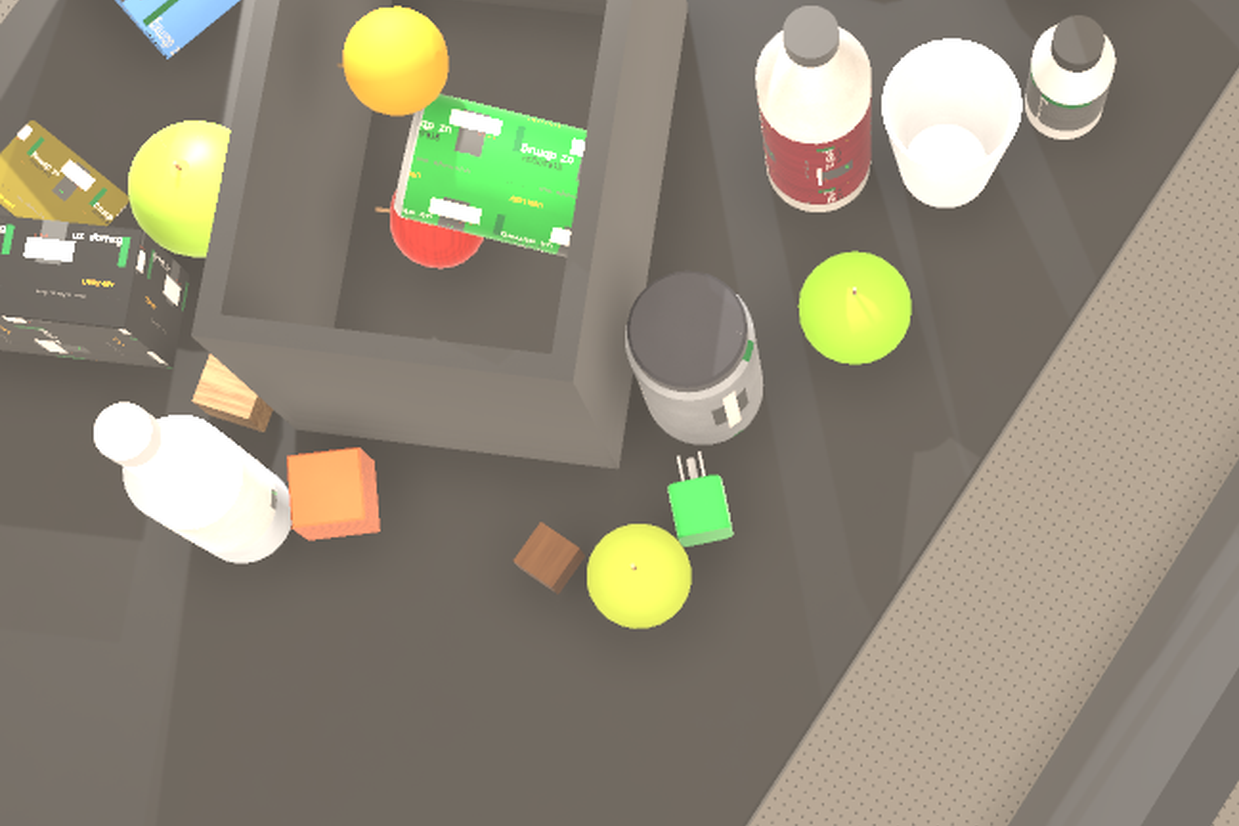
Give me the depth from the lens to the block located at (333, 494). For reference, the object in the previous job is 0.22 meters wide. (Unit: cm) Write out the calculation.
Real size ≈ 5.0 cm
Edge pixels: (290, 499), (375, 488)
Size in the image = √((375 - 290)² + (499 - 488)²) = 86 px
Focal length ≈ 2270 px
Depth = focal length × real size / size in the image = 2270 × 5.0 / 86 = 132.0 cm
